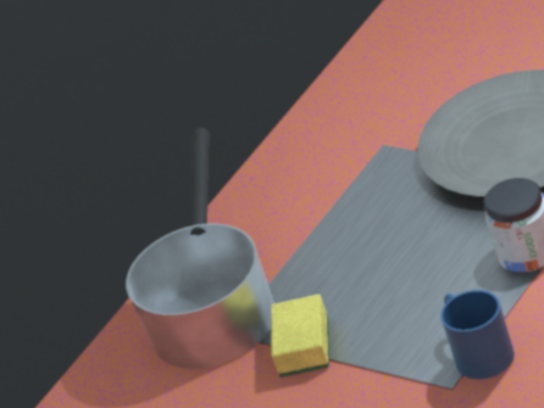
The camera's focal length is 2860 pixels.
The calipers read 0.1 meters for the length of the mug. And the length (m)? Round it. 0.1 meters
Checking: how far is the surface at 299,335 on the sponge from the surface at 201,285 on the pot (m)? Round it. 0.2 meters
